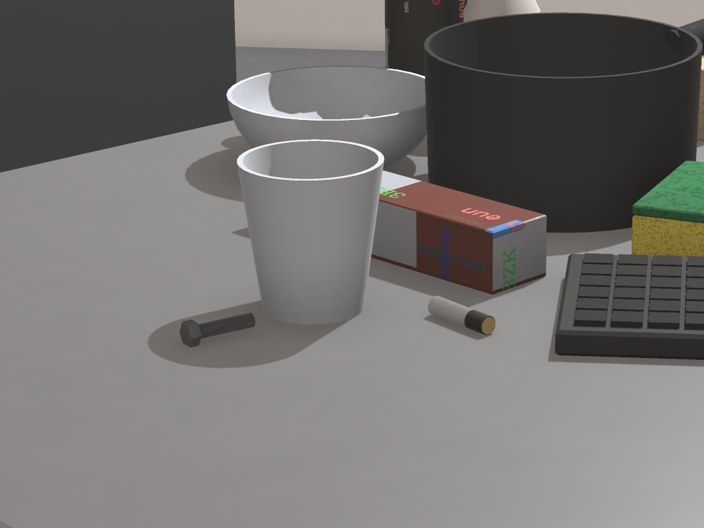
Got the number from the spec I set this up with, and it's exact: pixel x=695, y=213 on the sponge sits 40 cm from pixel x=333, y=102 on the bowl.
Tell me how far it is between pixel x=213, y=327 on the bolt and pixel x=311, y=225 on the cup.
about 8 cm

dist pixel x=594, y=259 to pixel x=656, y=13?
about 436 cm

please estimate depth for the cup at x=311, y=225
about 156 cm

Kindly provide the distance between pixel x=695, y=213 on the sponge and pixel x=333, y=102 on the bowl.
40 cm

